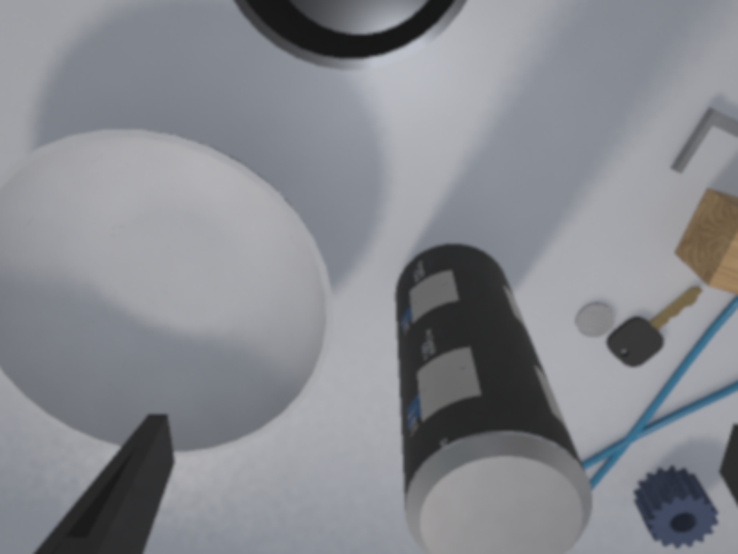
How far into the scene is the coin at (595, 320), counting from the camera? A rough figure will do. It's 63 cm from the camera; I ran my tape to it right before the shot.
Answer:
Relative to the camera, the coin at (595, 320) sits at a depth of 63 cm.
